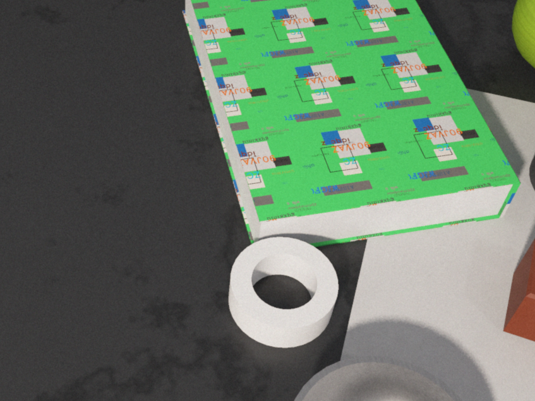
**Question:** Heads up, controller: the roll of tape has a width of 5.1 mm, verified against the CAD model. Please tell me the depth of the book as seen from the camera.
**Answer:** 45.3 centimetres.

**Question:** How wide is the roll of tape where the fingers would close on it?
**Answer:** I think there's been a mix-up: it looks like 5.1 centimetres, not 5.1 mm.

